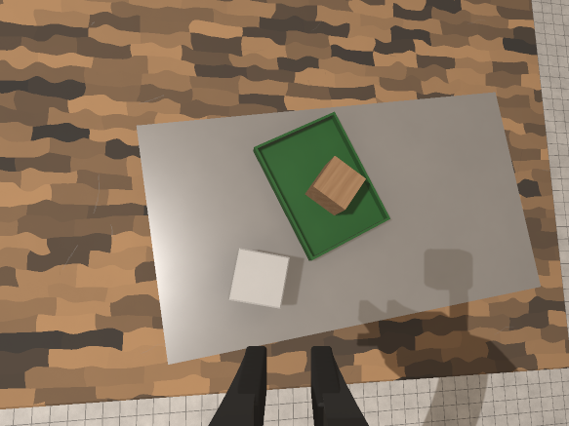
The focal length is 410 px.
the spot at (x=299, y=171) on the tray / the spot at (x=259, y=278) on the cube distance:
11.4cm
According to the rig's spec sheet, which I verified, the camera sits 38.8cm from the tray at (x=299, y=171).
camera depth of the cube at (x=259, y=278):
32.9cm
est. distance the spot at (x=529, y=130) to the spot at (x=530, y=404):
94.2cm
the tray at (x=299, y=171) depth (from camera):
38.8cm
